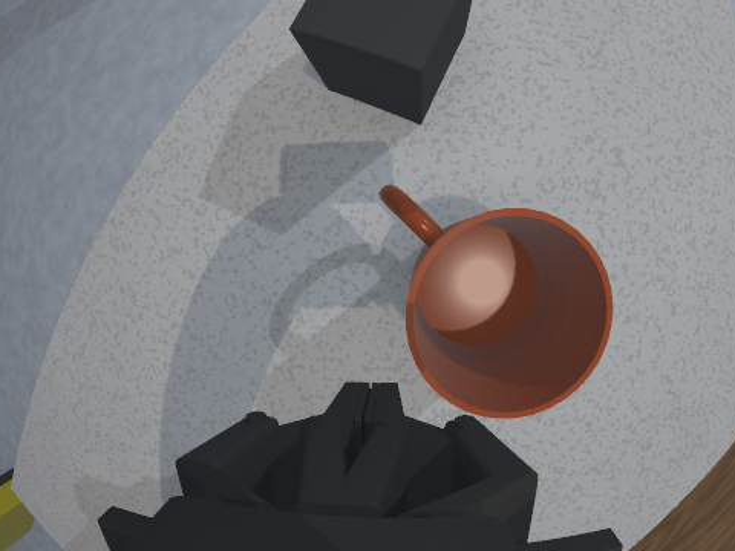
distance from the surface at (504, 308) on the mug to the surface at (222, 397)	0.22 m
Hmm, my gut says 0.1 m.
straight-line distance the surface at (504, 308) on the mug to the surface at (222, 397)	0.22 m
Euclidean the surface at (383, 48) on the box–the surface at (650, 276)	0.24 m
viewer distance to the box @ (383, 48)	0.16 m
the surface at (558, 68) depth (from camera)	0.24 m
